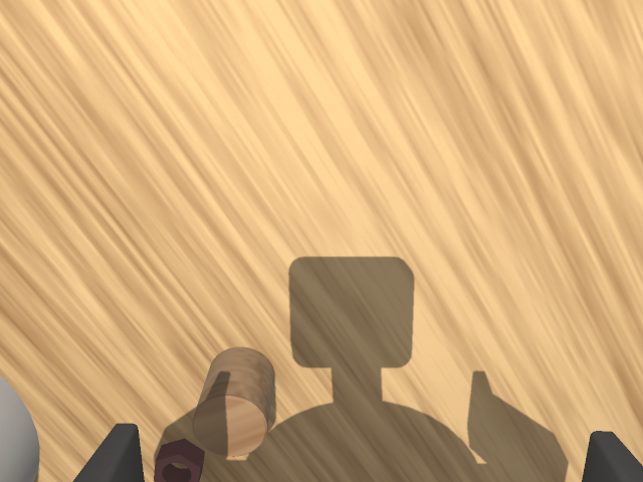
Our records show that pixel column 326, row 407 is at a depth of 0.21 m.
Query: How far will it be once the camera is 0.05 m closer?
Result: 0.16 m
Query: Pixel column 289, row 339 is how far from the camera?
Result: About 0.2 m
